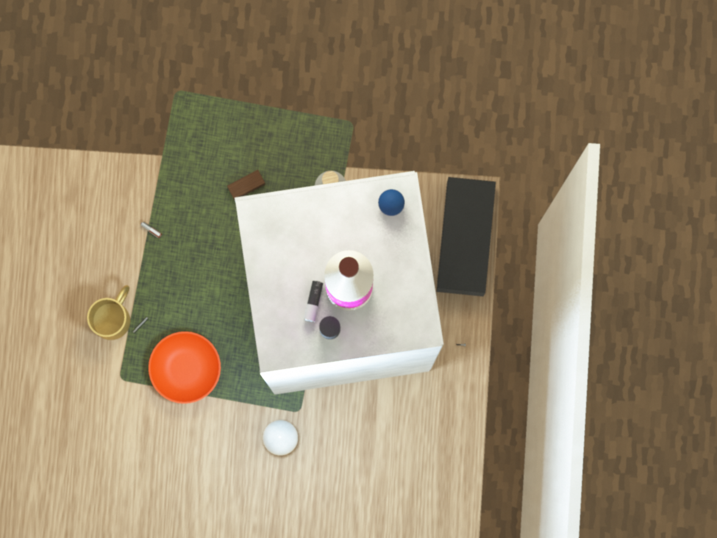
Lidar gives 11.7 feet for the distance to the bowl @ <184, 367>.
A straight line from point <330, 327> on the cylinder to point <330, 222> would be 0.5 feet long.
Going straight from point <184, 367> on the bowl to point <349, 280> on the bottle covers 2.6 feet.
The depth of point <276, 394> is 11.7 feet.
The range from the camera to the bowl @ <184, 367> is 11.7 feet.
